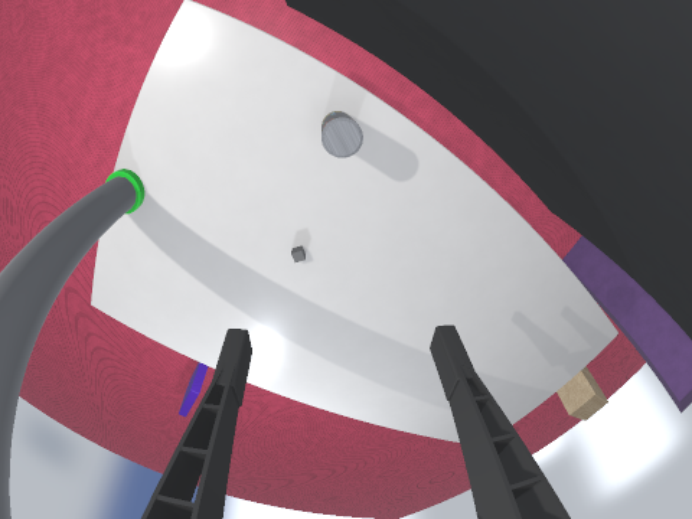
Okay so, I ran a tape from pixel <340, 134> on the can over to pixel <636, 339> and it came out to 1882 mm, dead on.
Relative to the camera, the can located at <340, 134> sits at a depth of 439 mm.
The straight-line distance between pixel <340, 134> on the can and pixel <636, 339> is 1882 mm.
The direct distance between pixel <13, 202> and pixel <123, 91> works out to 1376 mm.
